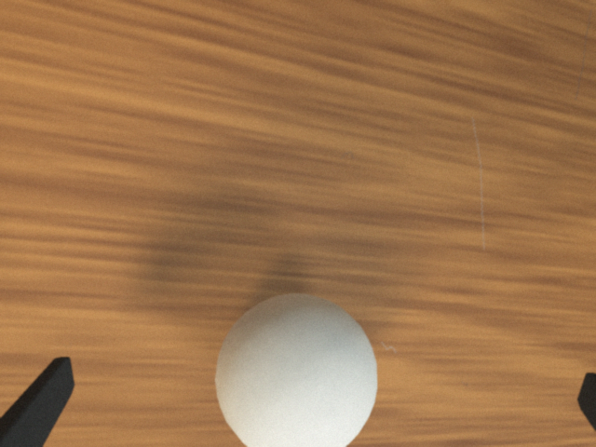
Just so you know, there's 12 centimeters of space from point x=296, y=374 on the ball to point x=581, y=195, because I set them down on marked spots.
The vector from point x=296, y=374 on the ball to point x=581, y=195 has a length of 12 centimeters.
